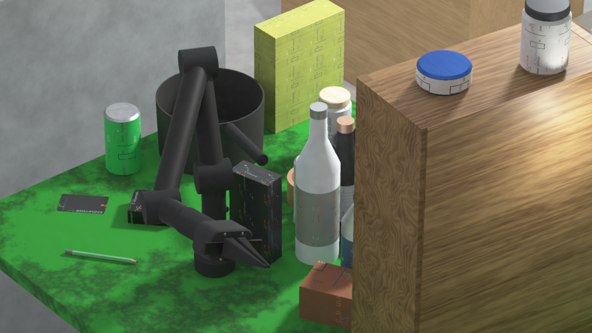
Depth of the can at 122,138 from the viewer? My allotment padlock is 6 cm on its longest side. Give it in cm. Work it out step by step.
True span ≈ 13.4 cm
Endpoints: (121, 102), (124, 175)
Span in pixels = sqrt((124 - 121)^2 + (175 - 102)^2) = 73 px
Focal length ≈ 2460 px
Distance = focal length * true span / span in pixels = 2460 * 13.4 / 73 = 451.6 cm
